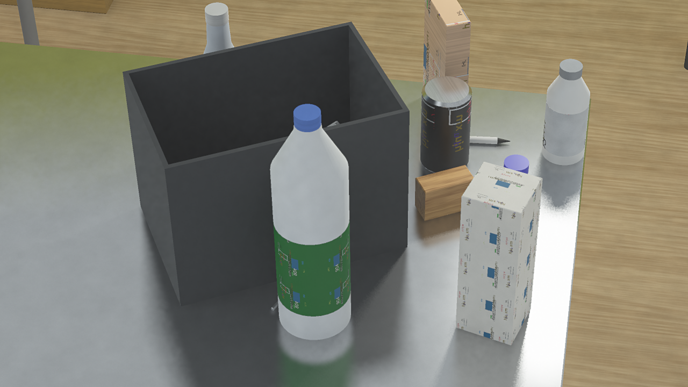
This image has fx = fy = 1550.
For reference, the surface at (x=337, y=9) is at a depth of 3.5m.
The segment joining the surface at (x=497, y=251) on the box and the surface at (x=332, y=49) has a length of 0.39m.
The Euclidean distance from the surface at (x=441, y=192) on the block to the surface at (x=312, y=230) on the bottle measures 0.3m.
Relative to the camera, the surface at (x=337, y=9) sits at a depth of 3.5m.
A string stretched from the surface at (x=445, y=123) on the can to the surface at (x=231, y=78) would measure 0.29m.
